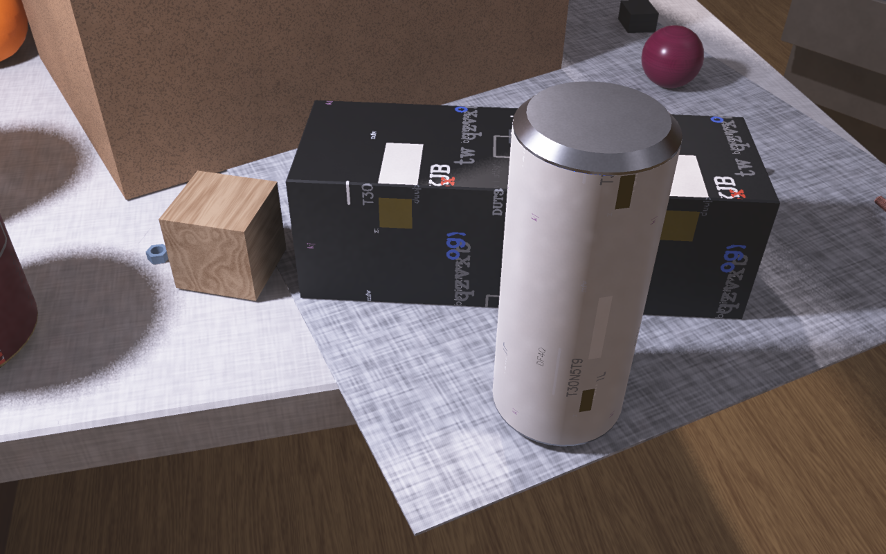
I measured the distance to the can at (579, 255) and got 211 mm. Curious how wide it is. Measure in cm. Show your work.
Depth ≈ 21.1 cm (given)
Edges: (503, 246), (650, 279)
Apparent span = √((650 - 503)² + (279 - 246)²) = 151 px
Focal length ≈ 840 px
Physical span = depth × apparent span / focal length = 21.1 × 151 / 840 = 3.8 cm
